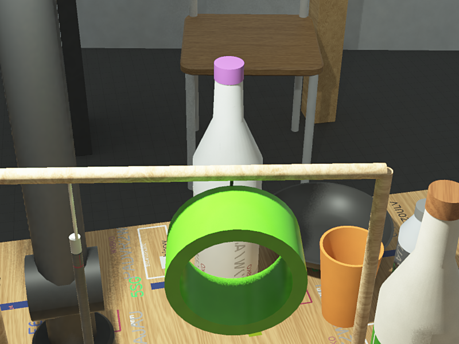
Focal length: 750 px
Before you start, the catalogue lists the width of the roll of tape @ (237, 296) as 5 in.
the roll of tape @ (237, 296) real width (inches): 5
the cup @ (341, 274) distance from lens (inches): 44
